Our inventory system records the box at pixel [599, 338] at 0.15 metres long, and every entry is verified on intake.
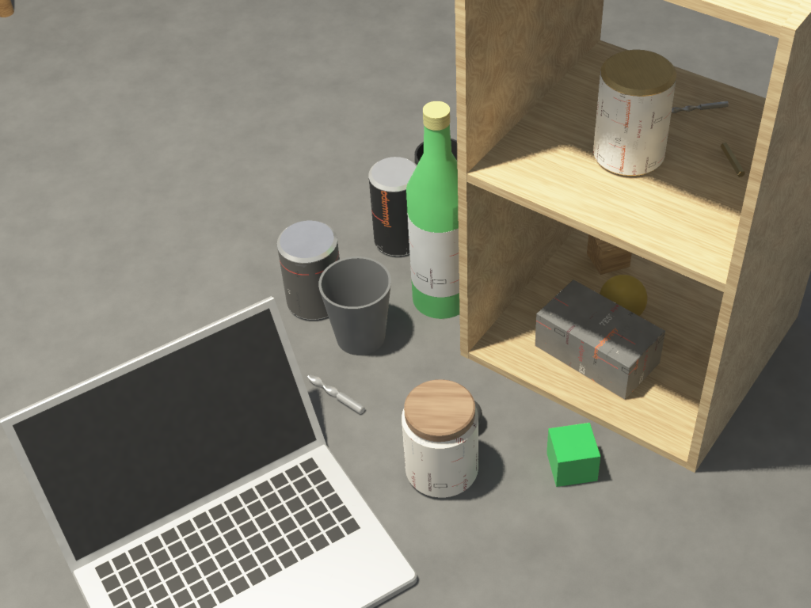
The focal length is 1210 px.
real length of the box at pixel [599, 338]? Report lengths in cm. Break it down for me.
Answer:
Real size = 15.0 cm (as stated)
There's nothing to calculate: the length is 15.0 cm.
